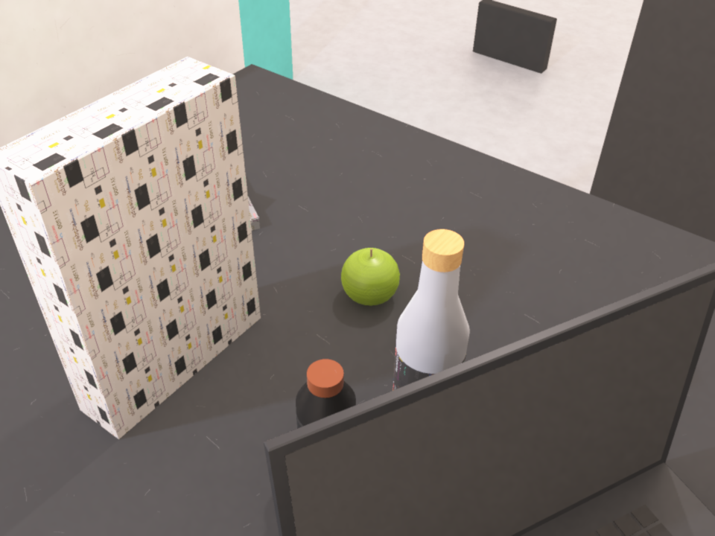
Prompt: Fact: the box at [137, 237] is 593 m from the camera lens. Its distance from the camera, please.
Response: About 593 mm, going by the photo. Is 593 m a typo?

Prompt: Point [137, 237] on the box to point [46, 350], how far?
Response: 252 mm

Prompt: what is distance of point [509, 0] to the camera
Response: 3871 mm

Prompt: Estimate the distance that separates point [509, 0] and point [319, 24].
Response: 1052 mm

